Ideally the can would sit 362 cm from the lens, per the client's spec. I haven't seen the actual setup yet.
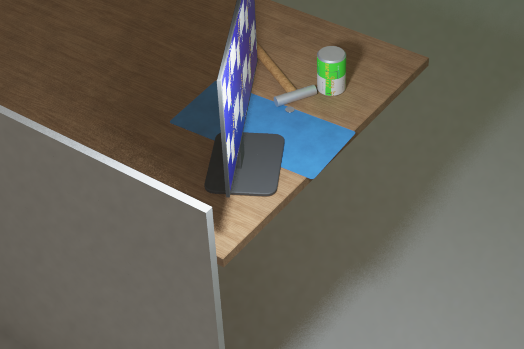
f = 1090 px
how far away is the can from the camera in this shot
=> About 272 cm from the camera.
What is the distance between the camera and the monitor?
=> 230 cm from the camera.
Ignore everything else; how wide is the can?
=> 7 cm wide.
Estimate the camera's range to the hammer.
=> The camera is 279 cm from the hammer.
